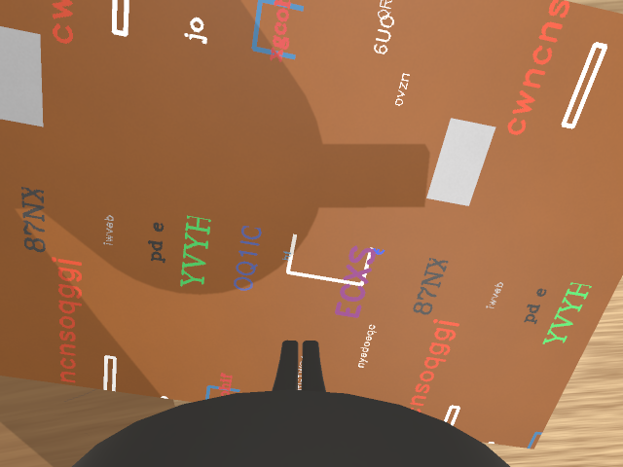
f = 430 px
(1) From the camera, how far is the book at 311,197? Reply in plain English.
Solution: The camera is separated from the book at 311,197 by 13.8 centimeters.
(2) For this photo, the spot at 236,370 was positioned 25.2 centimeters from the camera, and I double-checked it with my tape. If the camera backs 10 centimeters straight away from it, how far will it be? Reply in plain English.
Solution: That would be 35.2 centimeters.
